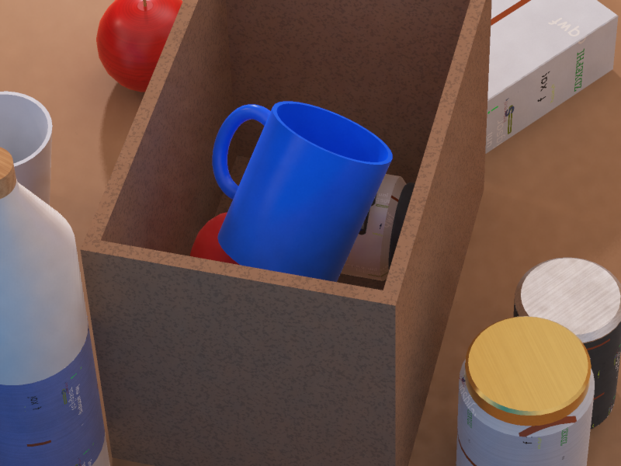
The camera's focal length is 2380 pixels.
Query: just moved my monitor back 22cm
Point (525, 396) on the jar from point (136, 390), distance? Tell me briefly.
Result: About 26cm, straight-line.
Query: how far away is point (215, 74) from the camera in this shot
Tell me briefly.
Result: Estimated at 170cm.
